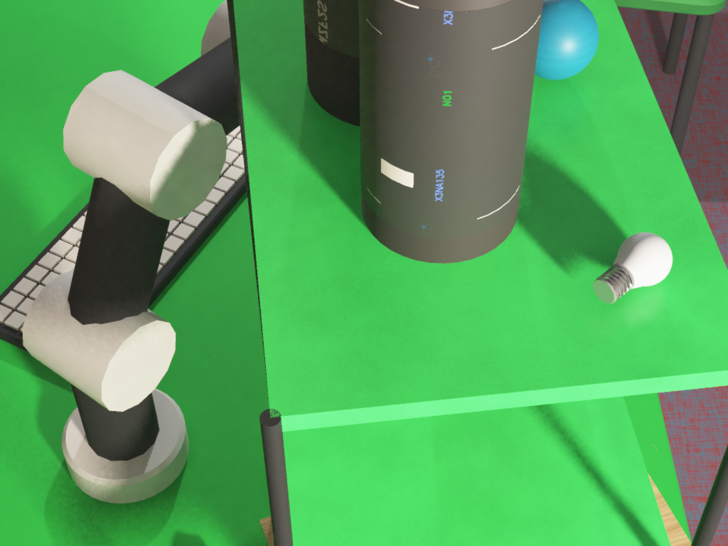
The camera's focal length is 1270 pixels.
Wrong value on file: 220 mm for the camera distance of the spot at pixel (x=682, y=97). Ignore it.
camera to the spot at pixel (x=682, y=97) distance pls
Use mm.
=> 2247
